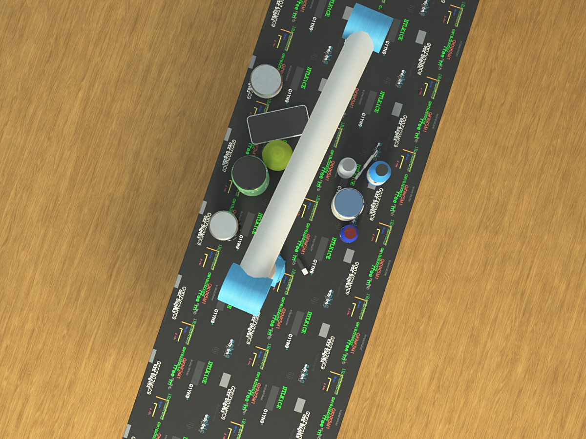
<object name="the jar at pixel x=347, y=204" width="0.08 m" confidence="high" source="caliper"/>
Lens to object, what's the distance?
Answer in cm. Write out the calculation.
Actual size = 8.0 cm (from the question)
Opposite edges: (335, 216), (359, 192)
Size in pixels = √((359 − 335)² + (216 − 192)²) = 34 px
Focal length ≈ 820 px
Distance = focal length × actual size ÷ size in pixels = 820 × 8.0 ÷ 34 = 192.9 cm
